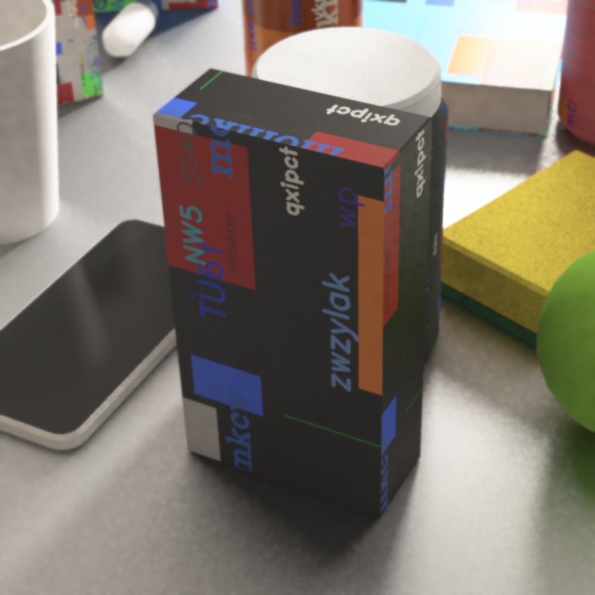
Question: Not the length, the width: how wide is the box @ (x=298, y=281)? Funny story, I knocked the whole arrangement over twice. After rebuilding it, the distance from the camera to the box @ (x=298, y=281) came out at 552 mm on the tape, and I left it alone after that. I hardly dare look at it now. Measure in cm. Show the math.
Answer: Distance from the camera = 55.2 cm, as given
Endpoints: (171, 288), (425, 297)
Span in pixels = sqrt((425 - 171)^2 + (297 - 288)^2) = 254 px
Focal length: about 1360 px
True span = distance from the camera * span in pixels / focal length = 55.2 * 254 / 1360 = 10.3 cm
